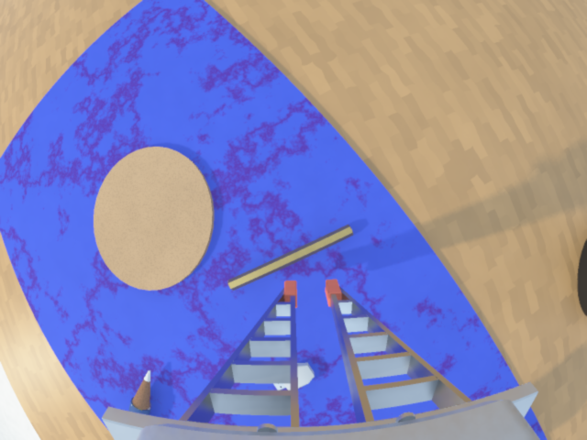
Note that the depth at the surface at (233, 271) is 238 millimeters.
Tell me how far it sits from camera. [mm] 238
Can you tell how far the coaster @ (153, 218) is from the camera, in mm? 241
